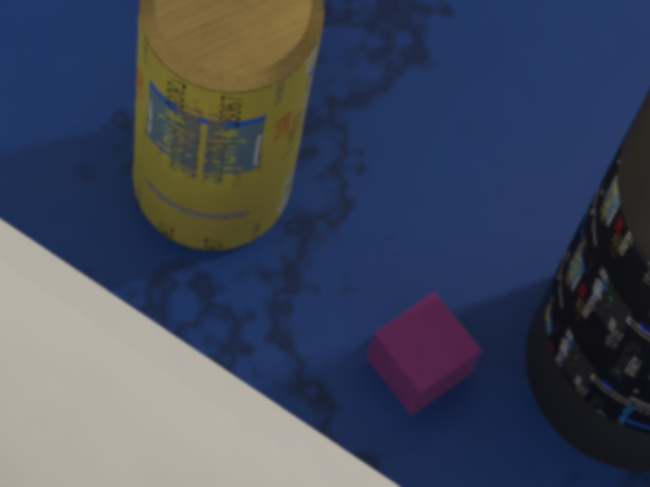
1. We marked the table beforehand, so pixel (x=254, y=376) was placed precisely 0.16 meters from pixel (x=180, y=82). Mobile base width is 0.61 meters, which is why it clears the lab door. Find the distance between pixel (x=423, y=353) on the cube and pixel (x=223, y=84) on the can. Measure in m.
0.156
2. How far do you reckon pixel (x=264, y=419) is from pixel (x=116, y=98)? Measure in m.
0.333
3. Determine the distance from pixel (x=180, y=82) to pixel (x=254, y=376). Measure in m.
0.16
